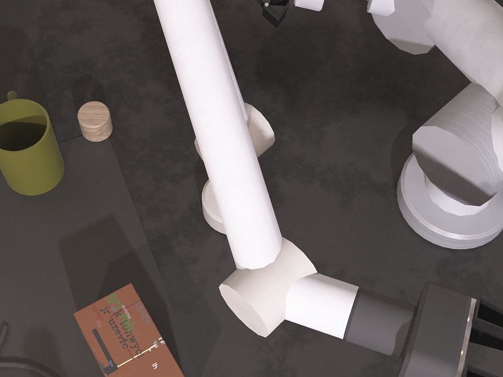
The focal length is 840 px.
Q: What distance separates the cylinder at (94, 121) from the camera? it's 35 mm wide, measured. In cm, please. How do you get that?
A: True size = 3.5 cm (given)
Opposite edges: (80, 125), (110, 117)
Apparent size = sqrt((110 - 80)^2 + (125 - 117)^2) = 31 px
Depth = focal length * true size / apparent size = 840 * 3.5 / 31 = 94.8 cm
